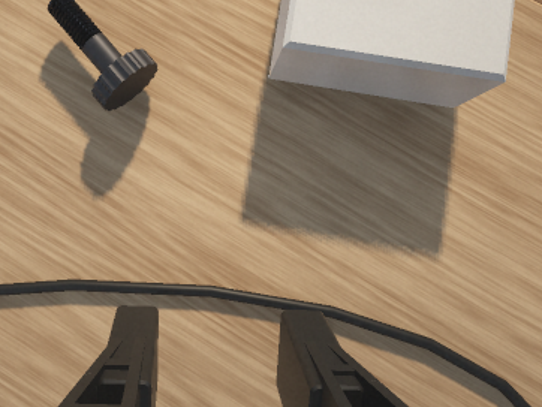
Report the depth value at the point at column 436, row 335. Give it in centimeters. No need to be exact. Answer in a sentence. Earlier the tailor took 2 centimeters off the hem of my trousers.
The range from the camera to the point at column 436, row 335 is 16 centimeters.
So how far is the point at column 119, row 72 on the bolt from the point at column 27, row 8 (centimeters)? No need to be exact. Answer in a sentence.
Measured in 3D, the distance from the point at column 119, row 72 on the bolt to the point at column 27, row 8 is 4 centimeters.
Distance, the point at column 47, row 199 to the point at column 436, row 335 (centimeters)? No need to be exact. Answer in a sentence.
A straight line from the point at column 47, row 199 to the point at column 436, row 335 would be 11 centimeters long.
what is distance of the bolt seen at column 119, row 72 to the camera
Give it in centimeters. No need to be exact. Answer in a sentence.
Seen from the camera, the bolt seen at column 119, row 72 lies at a depth of 13 centimeters.
